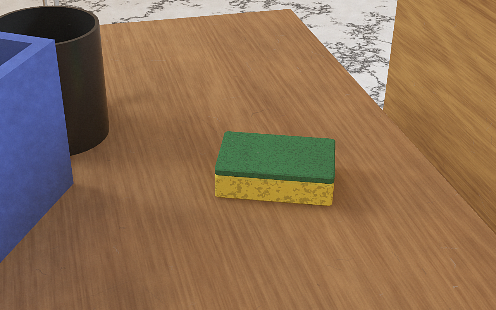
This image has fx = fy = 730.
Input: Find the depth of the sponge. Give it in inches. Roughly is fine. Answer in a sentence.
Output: The camera is separated from the sponge by 21 in.
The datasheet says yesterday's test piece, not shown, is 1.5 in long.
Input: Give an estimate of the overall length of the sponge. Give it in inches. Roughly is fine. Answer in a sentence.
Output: The longest visible dimension of the sponge is 3 in.
